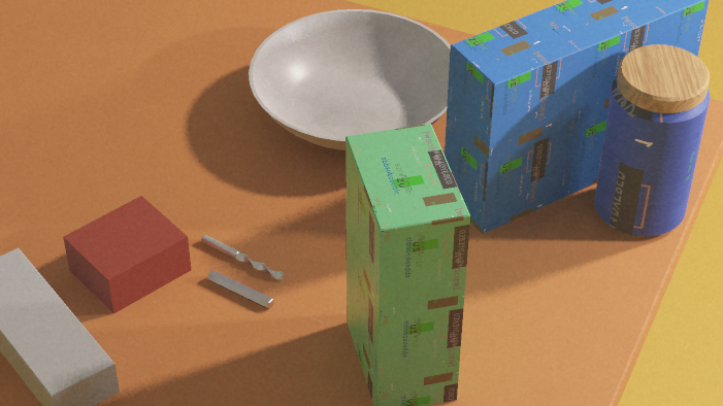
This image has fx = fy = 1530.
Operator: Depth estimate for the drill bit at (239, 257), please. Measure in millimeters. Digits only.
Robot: 1198
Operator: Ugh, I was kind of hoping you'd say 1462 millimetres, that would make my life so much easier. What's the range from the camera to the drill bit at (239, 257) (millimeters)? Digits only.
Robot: 1198
